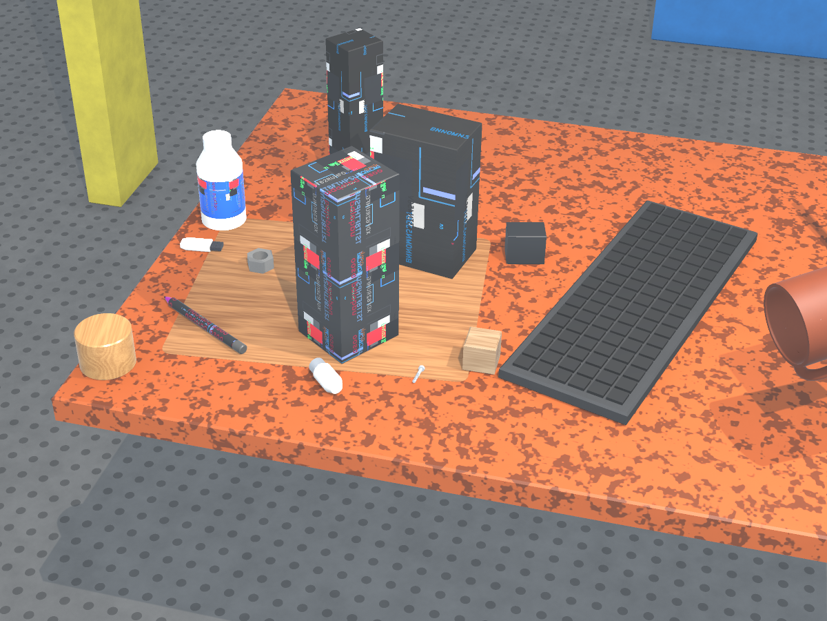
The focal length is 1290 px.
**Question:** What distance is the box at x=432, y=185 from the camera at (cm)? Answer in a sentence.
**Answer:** The distance between the lens and the box at x=432, y=185 is 128.9 centimeters.

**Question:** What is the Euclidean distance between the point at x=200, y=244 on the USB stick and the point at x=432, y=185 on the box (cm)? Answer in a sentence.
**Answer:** Going straight from the point at x=200, y=244 on the USB stick to the point at x=432, y=185 on the box covers 26.7 centimeters.

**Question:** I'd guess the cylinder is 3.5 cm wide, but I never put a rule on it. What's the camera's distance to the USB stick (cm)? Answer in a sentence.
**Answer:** Measured from the camera, the USB stick is 137.7 centimeters away.

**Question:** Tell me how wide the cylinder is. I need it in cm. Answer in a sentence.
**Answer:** The width of the cylinder is 5.2 centimeters.

